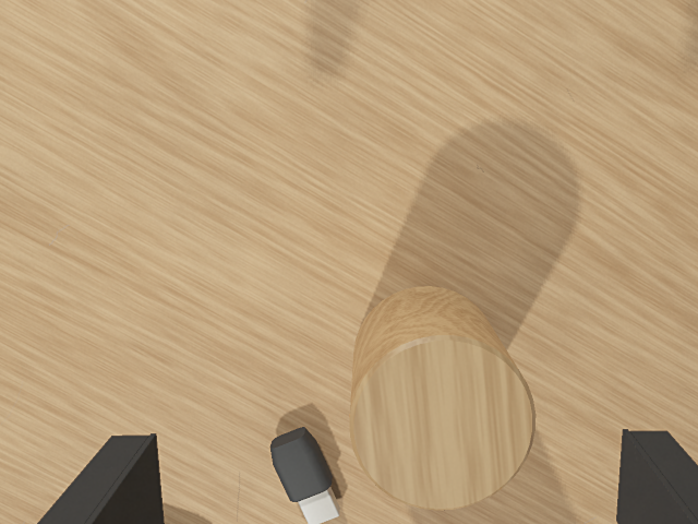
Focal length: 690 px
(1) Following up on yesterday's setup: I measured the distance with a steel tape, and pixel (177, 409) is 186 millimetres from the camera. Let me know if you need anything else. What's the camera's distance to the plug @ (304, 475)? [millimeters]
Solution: 179 millimetres
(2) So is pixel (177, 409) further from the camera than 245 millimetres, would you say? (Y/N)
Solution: N
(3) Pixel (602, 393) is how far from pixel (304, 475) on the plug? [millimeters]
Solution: 82 millimetres
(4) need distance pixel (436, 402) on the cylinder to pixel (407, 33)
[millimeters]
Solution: 89 millimetres
